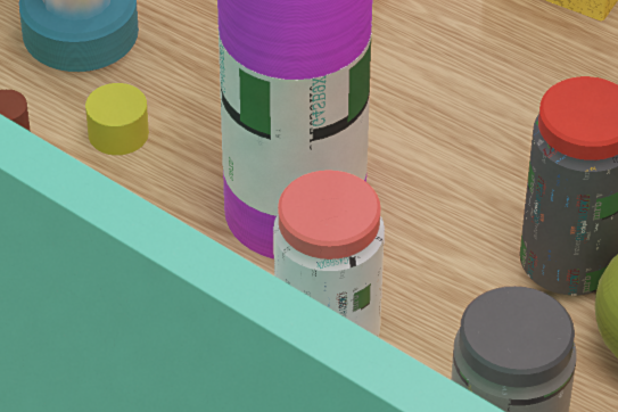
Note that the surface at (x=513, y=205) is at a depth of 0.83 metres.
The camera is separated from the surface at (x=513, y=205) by 0.83 metres.
